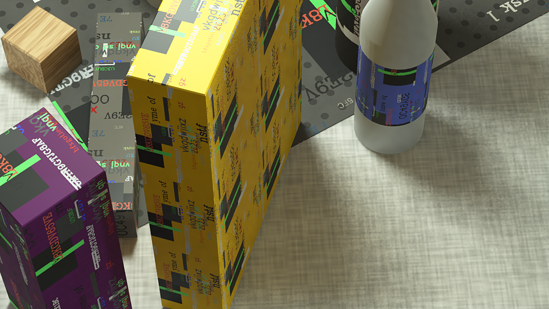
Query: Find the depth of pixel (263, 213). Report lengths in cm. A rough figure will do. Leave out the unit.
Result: 111
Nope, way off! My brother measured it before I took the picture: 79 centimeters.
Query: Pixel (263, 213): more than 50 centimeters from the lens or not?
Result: Yes
